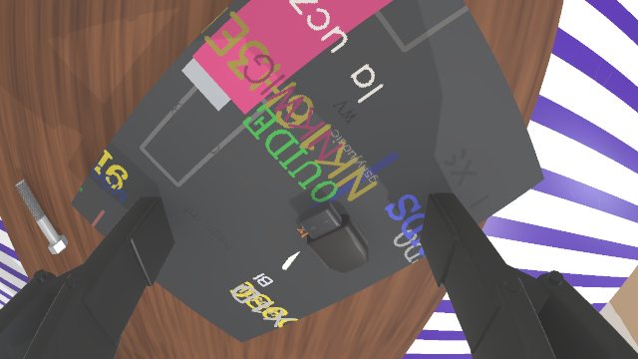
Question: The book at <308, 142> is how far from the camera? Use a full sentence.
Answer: The camera sees the book at <308, 142> at a depth of 104 millimetres.

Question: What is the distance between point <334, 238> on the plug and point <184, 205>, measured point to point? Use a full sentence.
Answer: The direct distance between point <334, 238> on the plug and point <184, 205> works out to 60 millimetres.

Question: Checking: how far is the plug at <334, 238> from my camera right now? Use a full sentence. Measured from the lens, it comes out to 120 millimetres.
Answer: The camera is separated from the plug at <334, 238> by 120 millimetres.

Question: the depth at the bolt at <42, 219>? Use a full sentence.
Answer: The depth at the bolt at <42, 219> is 149 millimetres.

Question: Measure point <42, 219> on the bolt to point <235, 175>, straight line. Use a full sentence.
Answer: Measured in 3D, the distance from point <42, 219> on the bolt to point <235, 175> is 152 millimetres.

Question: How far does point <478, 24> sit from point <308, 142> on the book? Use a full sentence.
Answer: As the crow flies, point <308, 142> on the book to point <478, 24> is 83 millimetres.

